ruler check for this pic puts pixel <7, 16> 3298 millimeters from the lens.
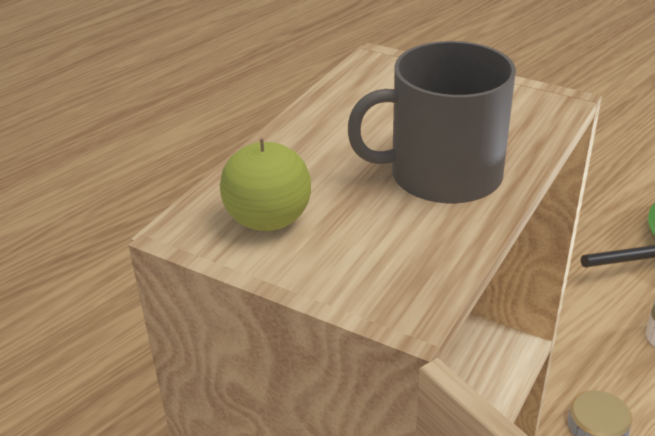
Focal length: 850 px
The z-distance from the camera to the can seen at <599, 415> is 1626 millimeters.
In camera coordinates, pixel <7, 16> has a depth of 3298 millimeters.
